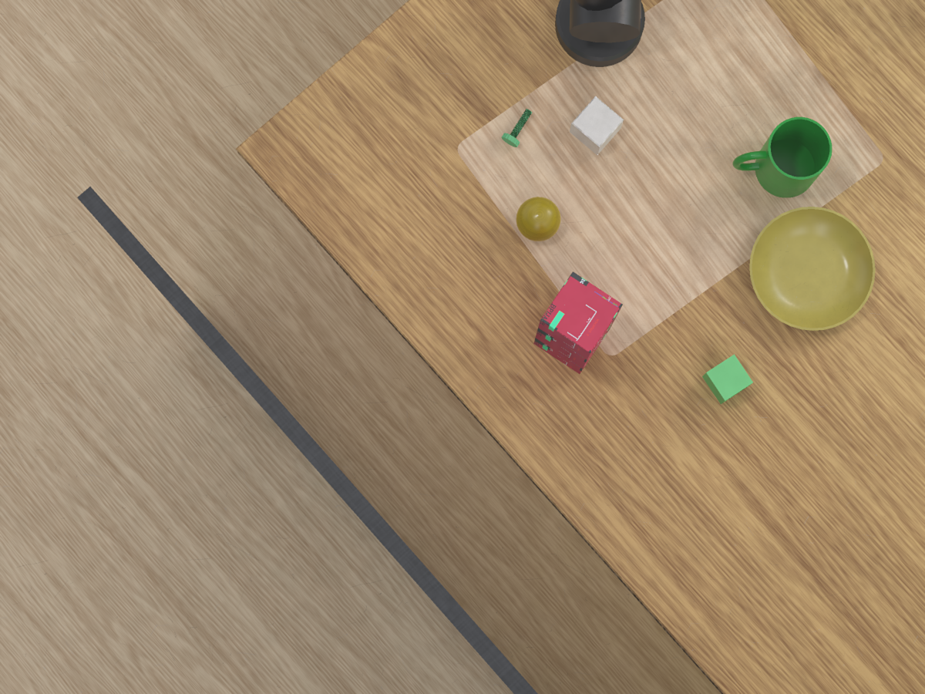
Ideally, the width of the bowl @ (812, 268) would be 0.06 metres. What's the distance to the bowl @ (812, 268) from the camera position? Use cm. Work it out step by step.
Real size ≈ 15.8 cm
Endpoints: (767, 224), (856, 312)
Size in pixels = √((856 − 767)² + (312 − 224)²) = 125 px
Focal length ≈ 1940 px
Distance from the camera = focal length × real size / size in pixels = 1940 × 15.8 / 125 = 245.2 cm
